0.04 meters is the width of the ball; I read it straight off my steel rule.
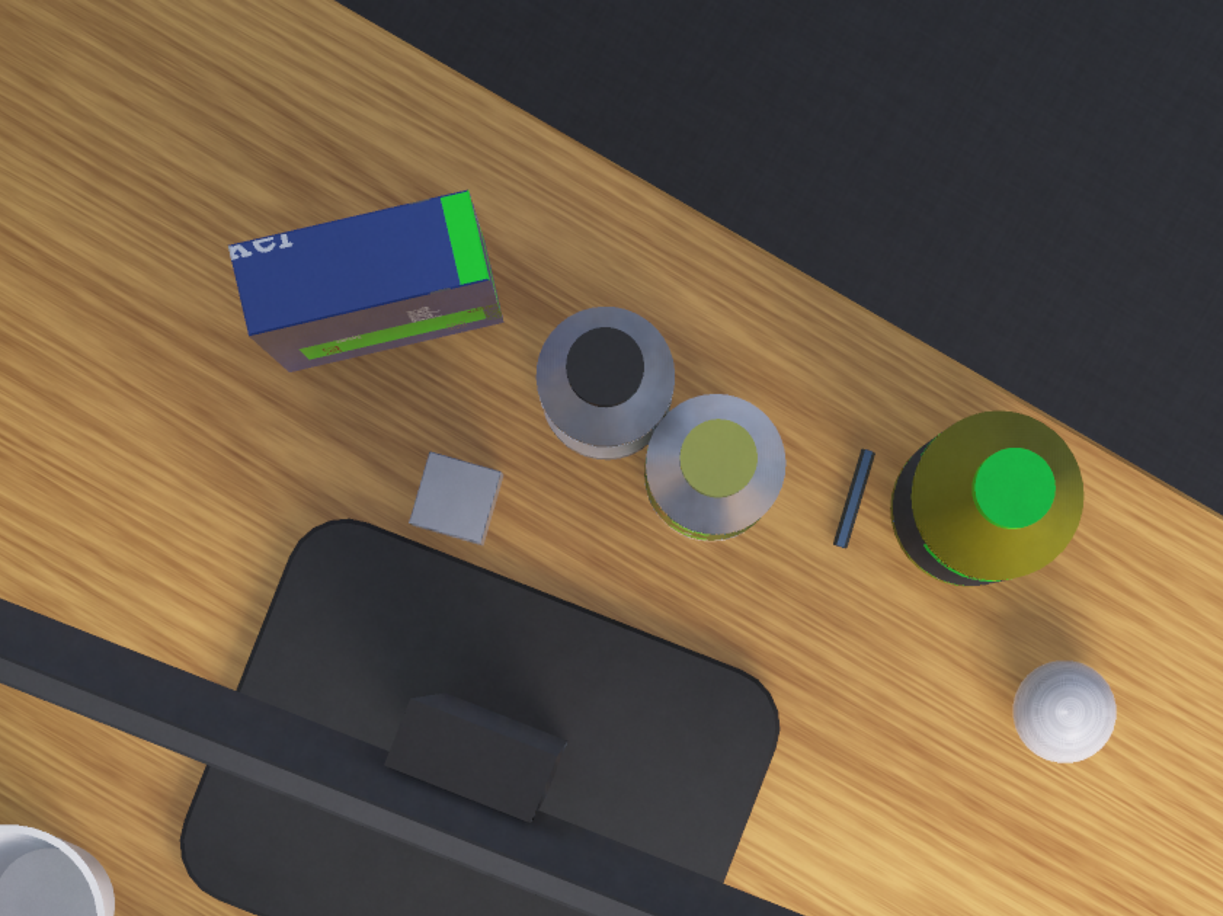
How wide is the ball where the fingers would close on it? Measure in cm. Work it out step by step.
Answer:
Physical size ≈ 4.0 cm (your figure)
So the width is 4.0 cm.
